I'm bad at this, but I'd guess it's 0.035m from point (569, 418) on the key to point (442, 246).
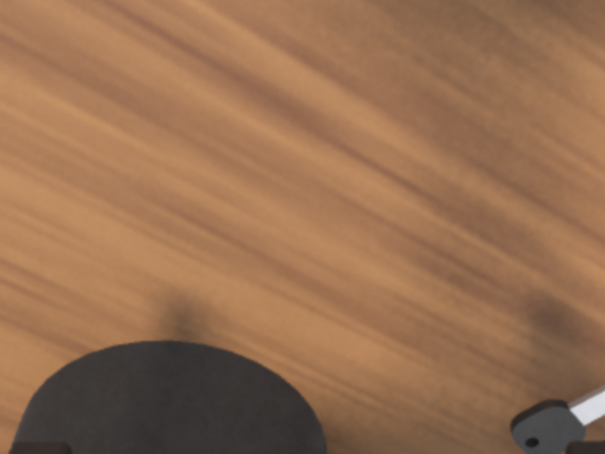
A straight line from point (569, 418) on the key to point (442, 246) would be 0.068m long.
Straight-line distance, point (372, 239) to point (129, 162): 0.06m.
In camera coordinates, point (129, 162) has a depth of 0.195m.
